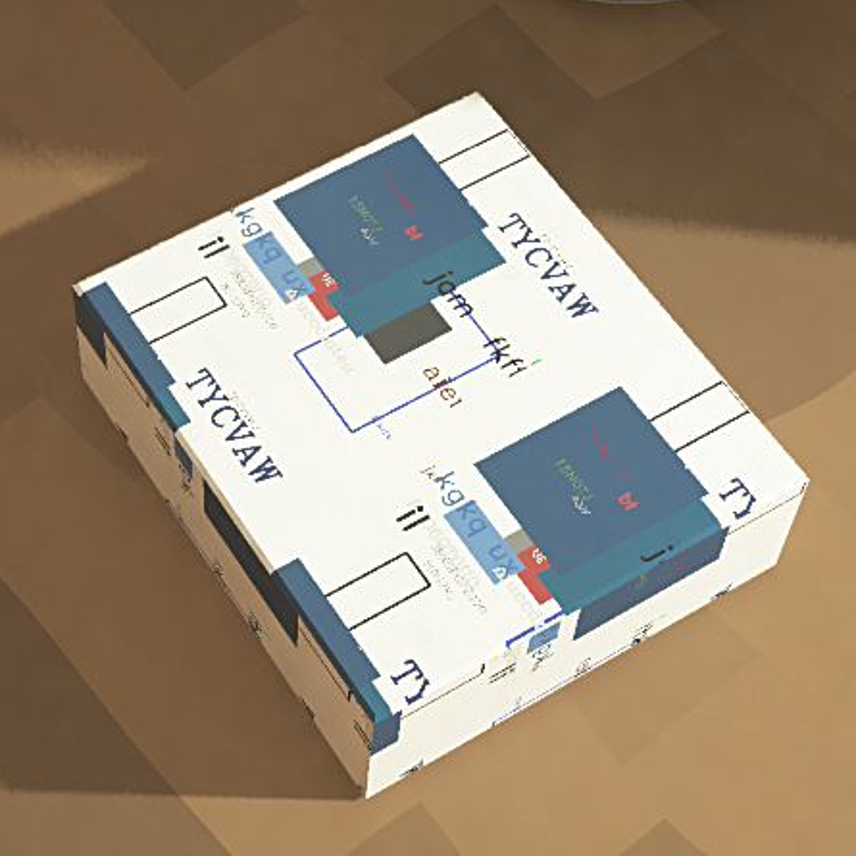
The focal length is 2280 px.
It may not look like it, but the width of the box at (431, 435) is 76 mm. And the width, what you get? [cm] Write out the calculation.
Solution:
Actual size = 7.6 cm (given)
So the width is 7.6 cm.
